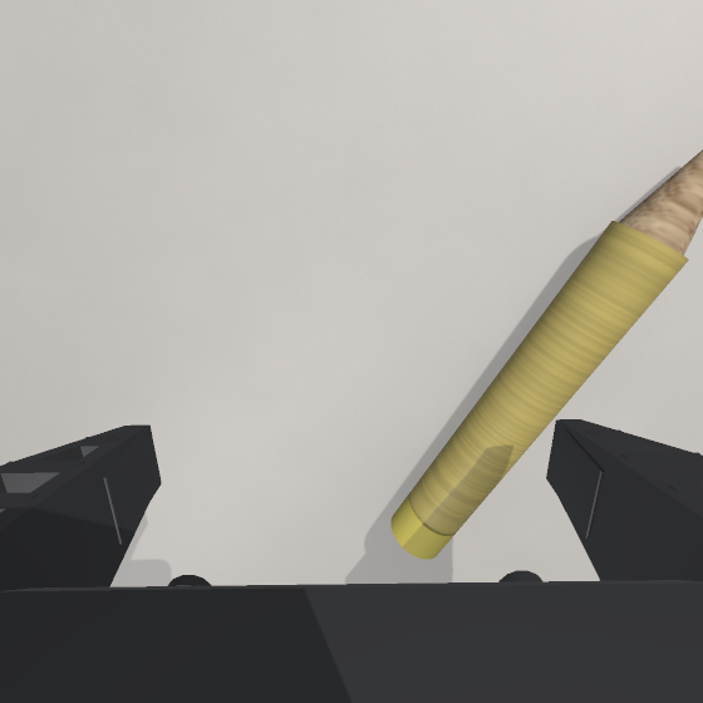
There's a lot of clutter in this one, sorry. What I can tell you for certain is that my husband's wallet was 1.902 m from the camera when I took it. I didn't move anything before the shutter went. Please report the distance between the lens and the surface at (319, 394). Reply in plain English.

Around 0.142 m.

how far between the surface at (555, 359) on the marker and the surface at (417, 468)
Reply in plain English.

Estimated: 0.06 m.

